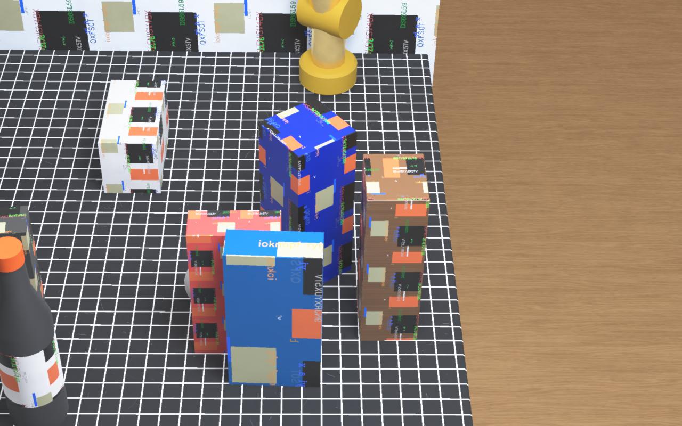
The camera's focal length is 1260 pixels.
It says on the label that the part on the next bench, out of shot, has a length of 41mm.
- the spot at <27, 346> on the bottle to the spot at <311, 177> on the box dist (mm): 342
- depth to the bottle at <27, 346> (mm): 1197
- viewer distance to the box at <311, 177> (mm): 1332
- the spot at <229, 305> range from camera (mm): 1255
